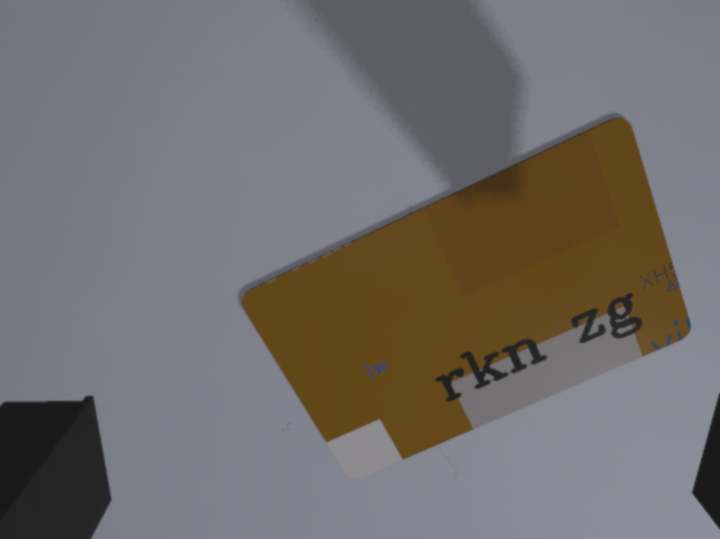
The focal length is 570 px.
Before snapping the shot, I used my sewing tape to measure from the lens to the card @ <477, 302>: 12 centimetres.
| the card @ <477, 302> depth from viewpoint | 12 centimetres |
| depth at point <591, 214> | 11 centimetres |
